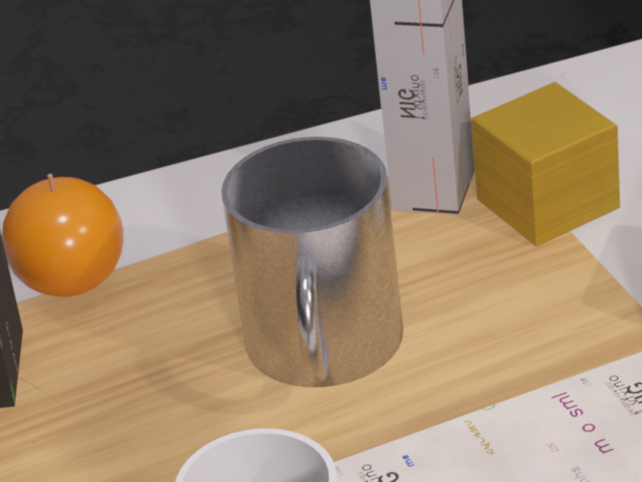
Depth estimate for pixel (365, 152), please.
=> 1149 millimetres.
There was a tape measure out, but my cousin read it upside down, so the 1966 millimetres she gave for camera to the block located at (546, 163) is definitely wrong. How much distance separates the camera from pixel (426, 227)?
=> 1256 millimetres.
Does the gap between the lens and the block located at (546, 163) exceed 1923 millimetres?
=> No.
